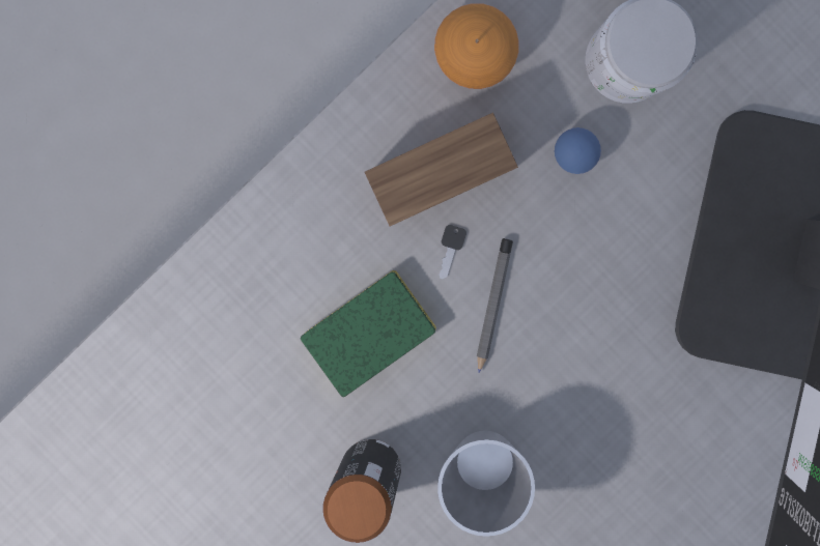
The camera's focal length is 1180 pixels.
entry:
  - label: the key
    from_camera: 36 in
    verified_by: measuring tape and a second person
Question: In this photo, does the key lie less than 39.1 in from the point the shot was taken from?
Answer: yes

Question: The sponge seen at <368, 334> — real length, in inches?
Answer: 3.5 in end to end.

